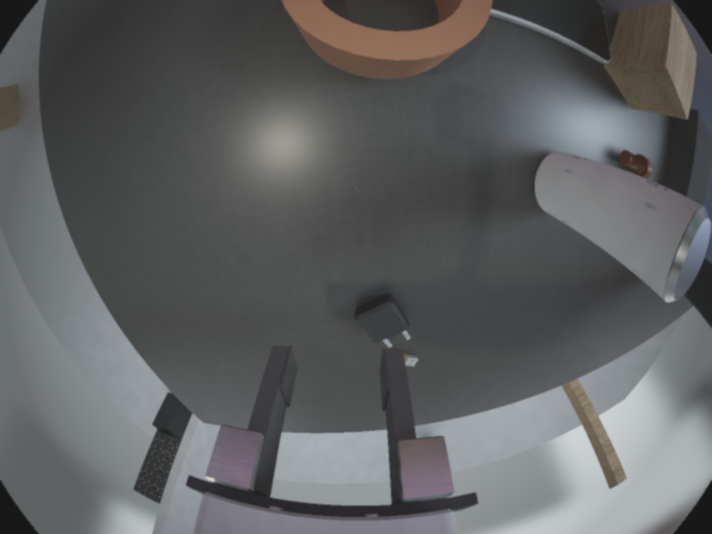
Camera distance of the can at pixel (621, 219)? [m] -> Approx. 0.08 m
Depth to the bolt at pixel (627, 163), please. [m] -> Approx. 0.125 m
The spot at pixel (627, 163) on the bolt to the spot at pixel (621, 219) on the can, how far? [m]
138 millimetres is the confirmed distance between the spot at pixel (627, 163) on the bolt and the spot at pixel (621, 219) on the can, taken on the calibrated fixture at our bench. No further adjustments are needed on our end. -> 0.138 m
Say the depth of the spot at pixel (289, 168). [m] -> Approx. 0.162 m
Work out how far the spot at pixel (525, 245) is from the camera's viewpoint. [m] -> Approx. 0.189 m
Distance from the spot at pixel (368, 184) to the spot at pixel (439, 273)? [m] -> Approx. 0.092 m
